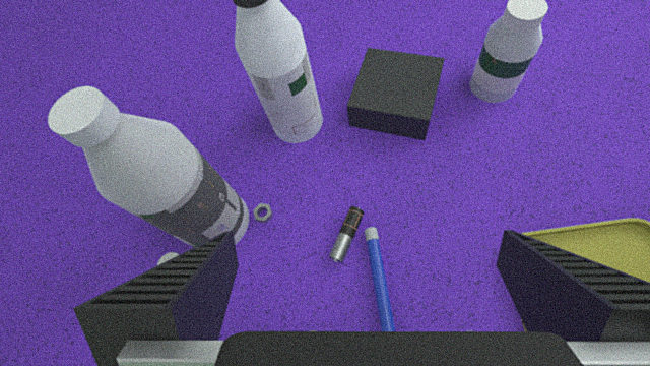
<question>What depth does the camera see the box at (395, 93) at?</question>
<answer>0.335 meters.</answer>
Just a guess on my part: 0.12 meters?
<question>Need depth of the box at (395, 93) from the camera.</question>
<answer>0.335 meters.</answer>
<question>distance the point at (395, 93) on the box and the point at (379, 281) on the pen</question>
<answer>0.175 meters.</answer>
